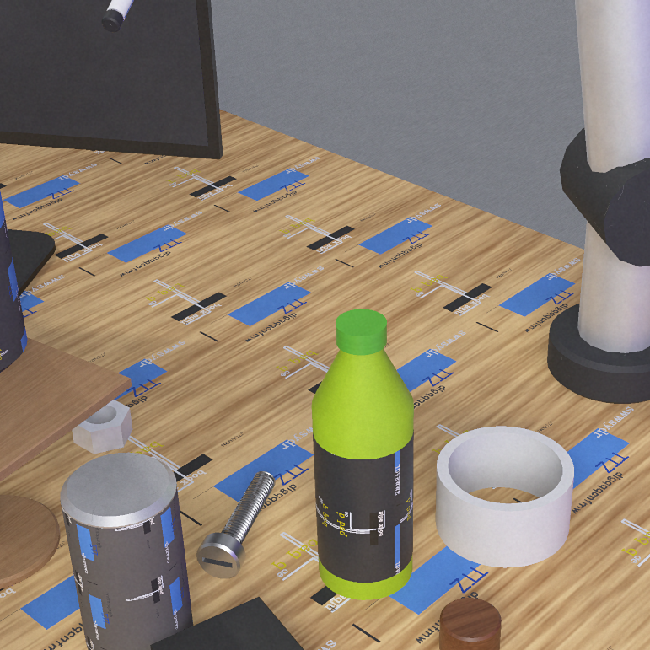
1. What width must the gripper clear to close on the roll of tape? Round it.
9 cm
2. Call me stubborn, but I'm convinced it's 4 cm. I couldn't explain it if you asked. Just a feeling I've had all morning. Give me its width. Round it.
9 cm
